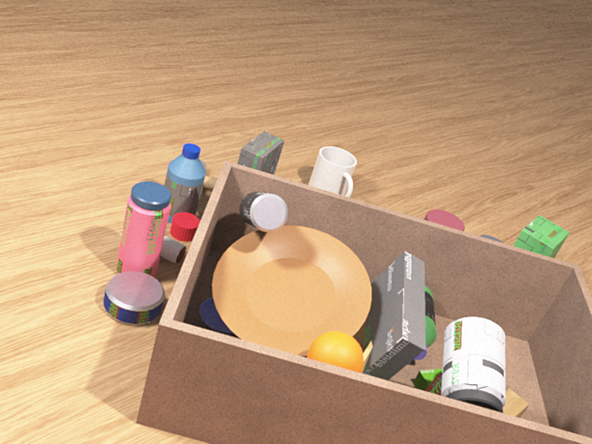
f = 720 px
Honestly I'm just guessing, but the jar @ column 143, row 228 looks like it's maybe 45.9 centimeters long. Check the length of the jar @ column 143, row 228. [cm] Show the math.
Depth ~ 107.0 cm
Opposite edges: (137, 271), (152, 182)
Span in pixels = sqrt((152 - 137)**2 + (271 - 182)**2) = 90 px
Actual span = depth * span in pixels / focal length = 107.0 * 90 / 720 = 13.4 cm
